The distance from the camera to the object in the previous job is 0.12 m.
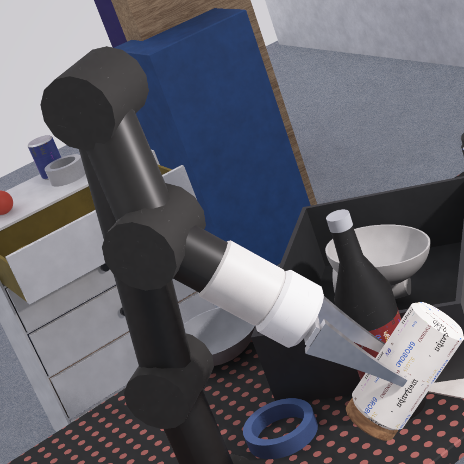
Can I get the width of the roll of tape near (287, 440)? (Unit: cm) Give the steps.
Depth ≈ 142.4 cm
Edges: (247, 442), (314, 414)
Size in pixels = √((314 − 247)² + (442 − 414)²) = 73 px
Focal length ≈ 1050 px
Real size = depth × size in pixels / focal length = 142.4 × 73 / 1050 = 9.9 cm
